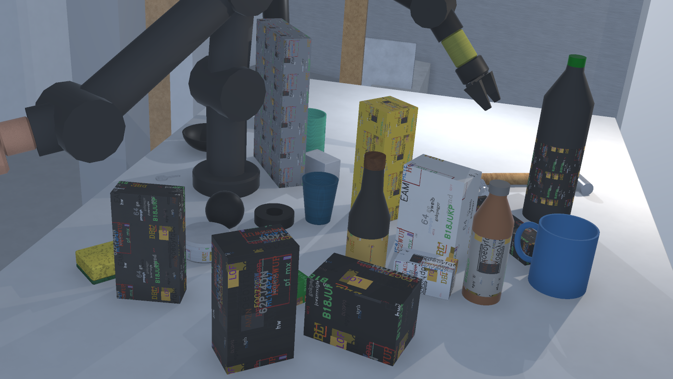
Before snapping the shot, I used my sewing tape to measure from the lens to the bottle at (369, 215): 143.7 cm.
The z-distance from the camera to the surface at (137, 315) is 144.2 cm.
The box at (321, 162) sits 203.3 cm from the camera.
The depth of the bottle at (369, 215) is 143.7 cm.
